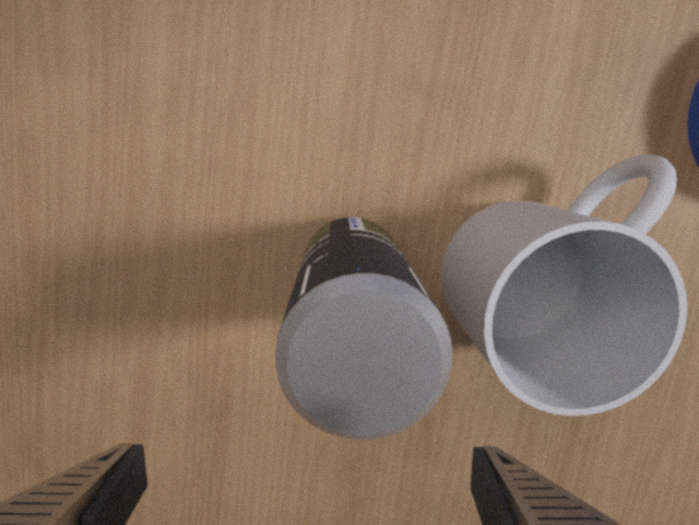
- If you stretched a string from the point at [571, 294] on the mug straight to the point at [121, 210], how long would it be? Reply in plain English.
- Going straight from the point at [571, 294] on the mug to the point at [121, 210] covers 25.2 cm.
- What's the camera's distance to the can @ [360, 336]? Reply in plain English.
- Measured from the camera, the can @ [360, 336] is 14.1 cm away.
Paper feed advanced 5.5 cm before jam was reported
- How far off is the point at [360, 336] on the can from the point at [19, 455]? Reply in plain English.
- From the point at [360, 336] on the can to the point at [19, 455] it is 27 cm.
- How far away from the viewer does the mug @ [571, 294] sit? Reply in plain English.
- In camera coordinates, the mug @ [571, 294] has a depth of 27.6 cm.
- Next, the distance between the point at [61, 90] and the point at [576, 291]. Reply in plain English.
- The 3D distance between the point at [61, 90] and the point at [576, 291] comes to 29.4 cm.
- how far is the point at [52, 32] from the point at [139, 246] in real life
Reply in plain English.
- Measured point to point, the point at [139, 246] and the point at [52, 32] are 11.3 cm apart.
